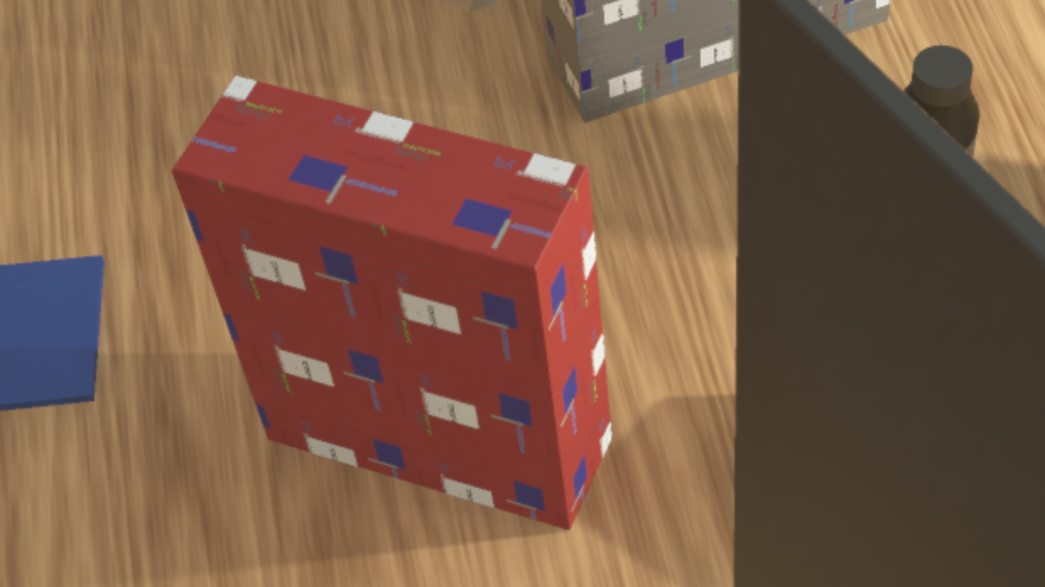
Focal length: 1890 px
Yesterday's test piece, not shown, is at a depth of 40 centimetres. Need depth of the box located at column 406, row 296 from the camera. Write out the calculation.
Physical size ≈ 18.4 cm
Opposite edges: (200, 249), (603, 355)
Size in the image = sqrt((603 - 200)^2 + (355 - 249)^2) = 417 px
Distance = focal length * physical size / size in the image = 1890 * 18.4 / 417 = 83.4 cm
